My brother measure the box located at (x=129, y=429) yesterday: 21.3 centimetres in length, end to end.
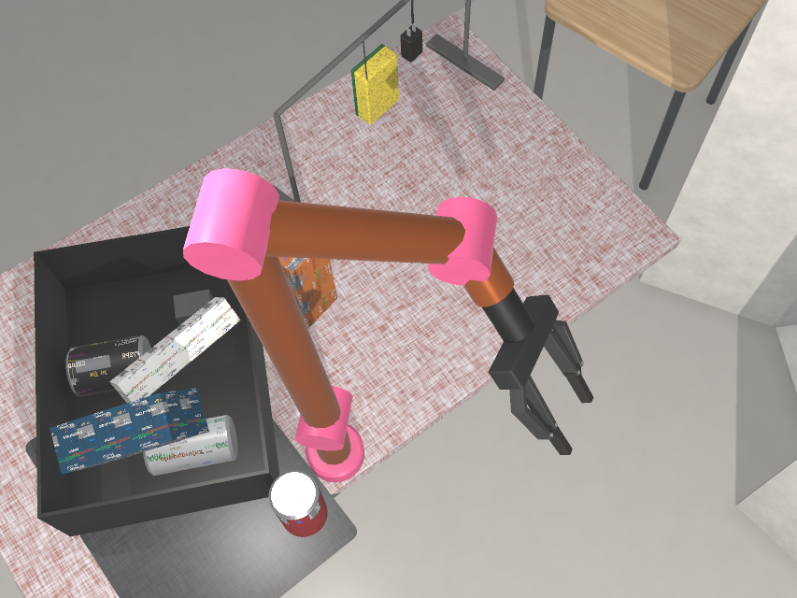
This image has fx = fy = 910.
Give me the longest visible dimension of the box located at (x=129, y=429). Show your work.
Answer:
Physical size ≈ 21.3 cm (your figure)
No estimate is needed, so the answer is 21.3 cm.
